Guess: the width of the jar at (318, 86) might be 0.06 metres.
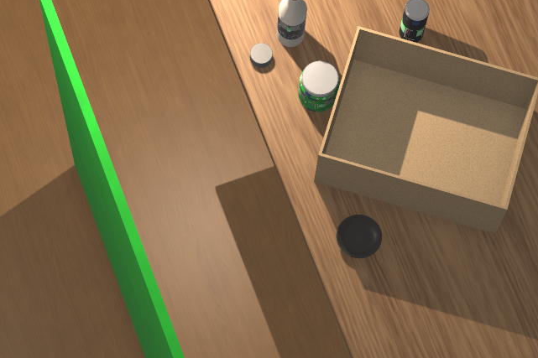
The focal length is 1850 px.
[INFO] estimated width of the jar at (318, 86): 0.08 metres.
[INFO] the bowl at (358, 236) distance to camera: 3.89 metres.
